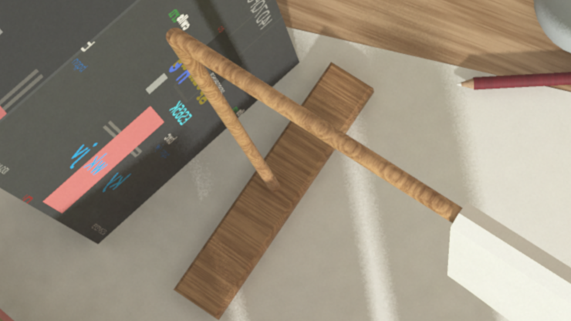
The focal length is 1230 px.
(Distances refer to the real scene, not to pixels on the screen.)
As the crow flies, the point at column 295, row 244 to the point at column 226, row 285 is 47 mm.
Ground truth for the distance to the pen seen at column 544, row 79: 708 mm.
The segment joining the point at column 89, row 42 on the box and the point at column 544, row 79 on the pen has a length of 297 mm.
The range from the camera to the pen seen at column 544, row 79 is 708 mm.
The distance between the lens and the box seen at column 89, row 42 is 523 mm.
